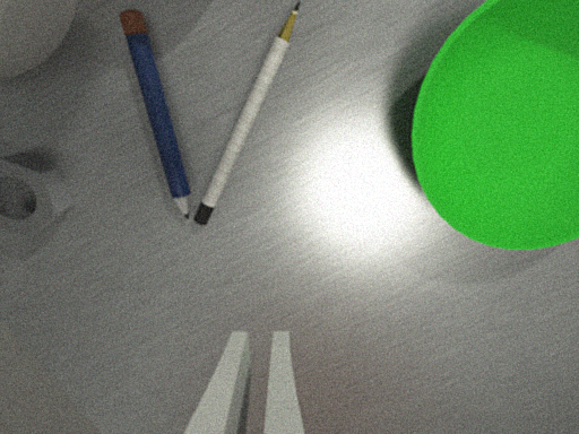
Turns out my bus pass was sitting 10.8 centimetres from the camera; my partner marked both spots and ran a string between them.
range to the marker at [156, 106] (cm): 20
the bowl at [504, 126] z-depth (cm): 21.4
